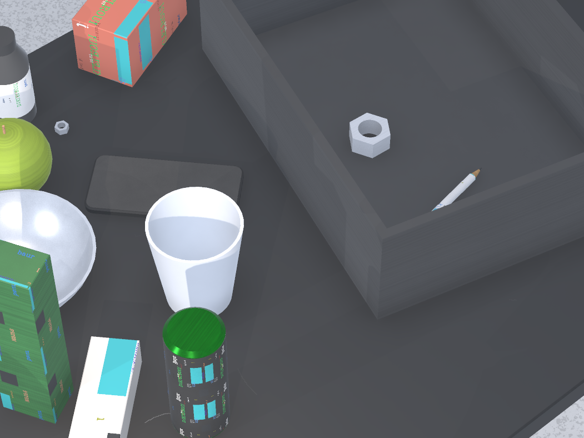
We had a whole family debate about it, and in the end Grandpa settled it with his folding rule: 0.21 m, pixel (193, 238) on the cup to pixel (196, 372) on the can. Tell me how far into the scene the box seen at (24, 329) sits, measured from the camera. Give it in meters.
1.43 m.

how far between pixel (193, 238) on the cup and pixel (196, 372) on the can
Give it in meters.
0.21 m.

